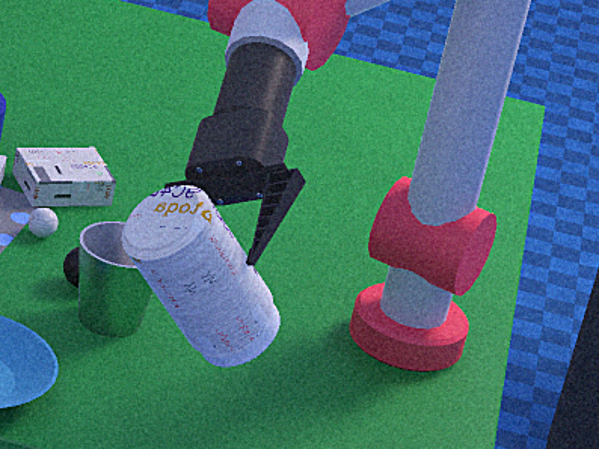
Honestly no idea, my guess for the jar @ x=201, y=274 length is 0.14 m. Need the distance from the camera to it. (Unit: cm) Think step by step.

Physical size ≈ 14.3 cm
Edge pixels: (148, 196), (254, 355)
Apparent size = √((254 − 148)² + (355 − 196)²) = 191 px
Focal length ≈ 2450 px
Distance = focal length × physical size / apparent size = 2450 × 14.3 / 191 = 183.4 cm
